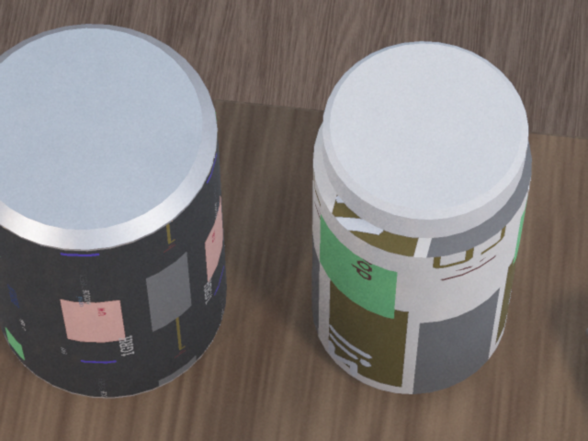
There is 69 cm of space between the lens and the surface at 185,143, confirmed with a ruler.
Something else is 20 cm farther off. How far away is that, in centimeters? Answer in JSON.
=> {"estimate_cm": 89}
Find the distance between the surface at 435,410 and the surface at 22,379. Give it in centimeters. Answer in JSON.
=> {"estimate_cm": 13}
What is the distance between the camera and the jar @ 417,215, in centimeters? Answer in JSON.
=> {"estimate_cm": 67}
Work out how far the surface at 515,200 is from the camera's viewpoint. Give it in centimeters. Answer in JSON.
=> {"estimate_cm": 69}
